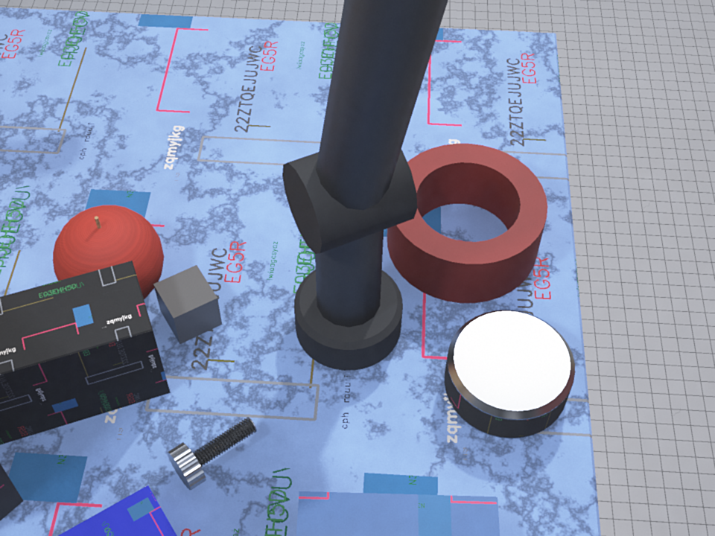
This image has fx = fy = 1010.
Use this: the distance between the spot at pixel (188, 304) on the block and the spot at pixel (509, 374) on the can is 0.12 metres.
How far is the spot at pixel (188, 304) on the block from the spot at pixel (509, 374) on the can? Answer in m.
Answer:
0.12 metres
